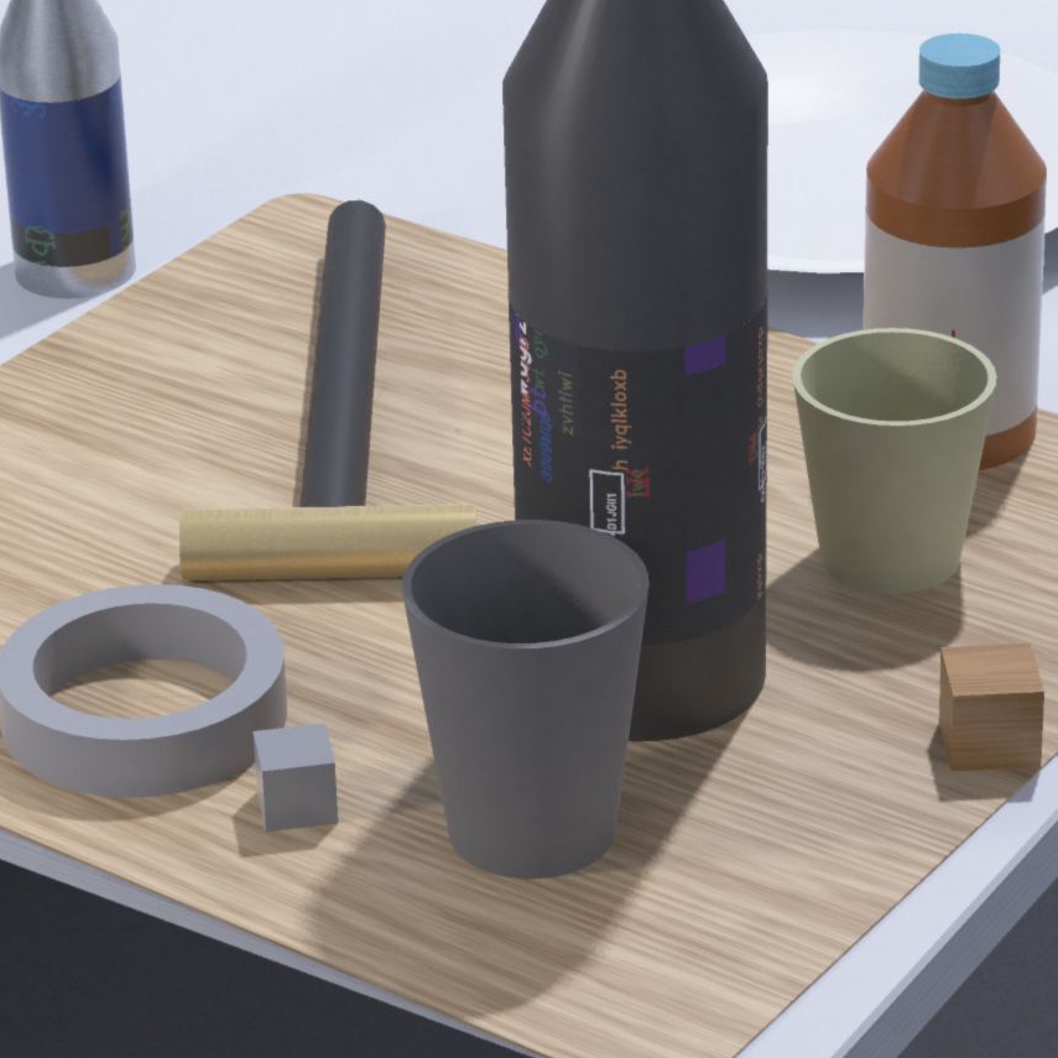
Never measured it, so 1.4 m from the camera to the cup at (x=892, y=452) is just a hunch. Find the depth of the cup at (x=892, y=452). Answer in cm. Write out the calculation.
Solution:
Physical span ≈ 9.8 cm
Opposite edges: (852, 587), (904, 329)
Span in the image = √((904 − 852)² + (587 − 329)²) = 263 px
Focal length ≈ 4290 px
Depth = focal length × physical span ÷ span in the image = 4290 × 9.8 ÷ 263 = 159.9 cm
